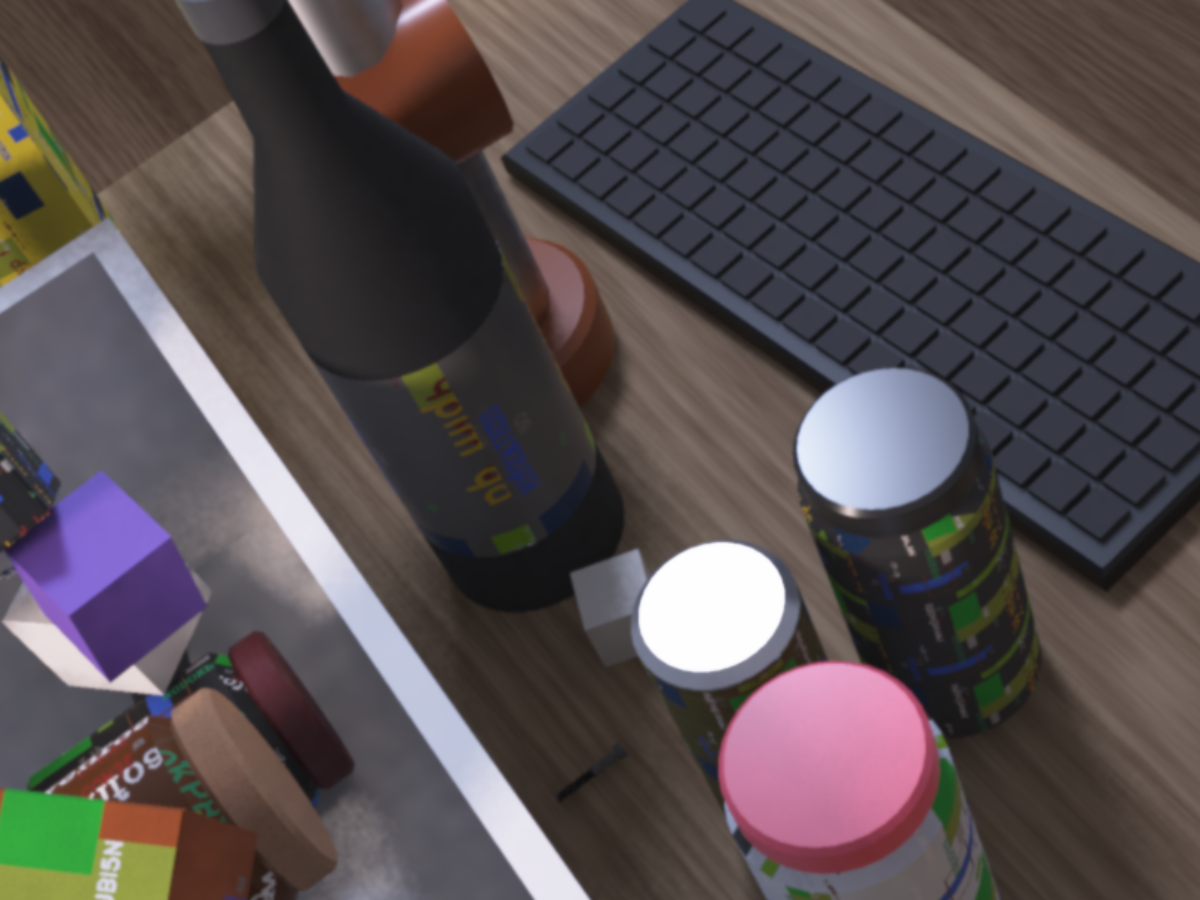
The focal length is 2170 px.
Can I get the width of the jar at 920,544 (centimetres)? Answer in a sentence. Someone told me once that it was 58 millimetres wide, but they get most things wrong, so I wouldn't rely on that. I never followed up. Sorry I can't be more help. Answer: Width-wise, the jar at 920,544 comes in at 6 cm.
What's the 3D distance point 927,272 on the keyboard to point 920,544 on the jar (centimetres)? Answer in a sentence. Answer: From point 927,272 on the keyboard to point 920,544 on the jar it is 22.8 cm.
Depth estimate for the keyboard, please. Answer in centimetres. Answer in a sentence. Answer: The depth of the keyboard is 86.6 cm.
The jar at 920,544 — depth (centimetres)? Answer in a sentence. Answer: The jar at 920,544 is at a depth of 66.2 cm.
